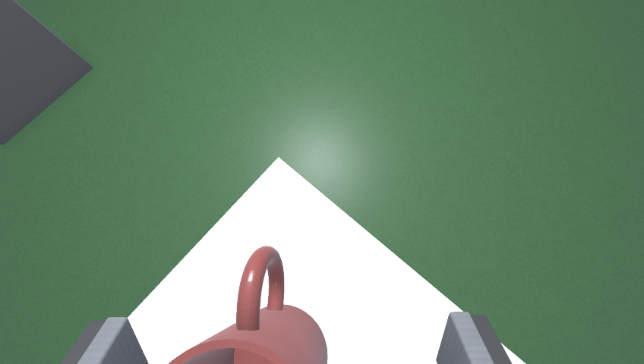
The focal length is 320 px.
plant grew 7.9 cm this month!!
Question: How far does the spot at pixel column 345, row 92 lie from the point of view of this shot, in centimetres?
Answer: 122.4 cm

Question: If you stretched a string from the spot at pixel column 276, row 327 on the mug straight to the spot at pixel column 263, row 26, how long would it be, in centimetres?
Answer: 139.2 cm

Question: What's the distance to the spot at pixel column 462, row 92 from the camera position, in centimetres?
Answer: 120.7 cm

